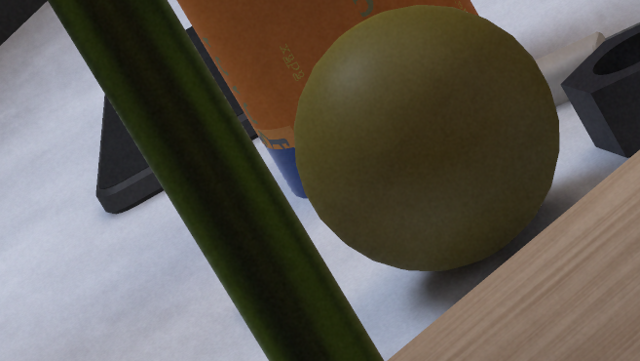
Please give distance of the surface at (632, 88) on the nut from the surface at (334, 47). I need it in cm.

7 centimetres

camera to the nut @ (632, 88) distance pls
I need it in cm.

64 centimetres

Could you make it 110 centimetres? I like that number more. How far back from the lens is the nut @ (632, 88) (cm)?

64 centimetres

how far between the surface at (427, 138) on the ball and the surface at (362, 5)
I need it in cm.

12 centimetres

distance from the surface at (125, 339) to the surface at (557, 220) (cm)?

18 centimetres

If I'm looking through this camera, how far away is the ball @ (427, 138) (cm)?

60 centimetres

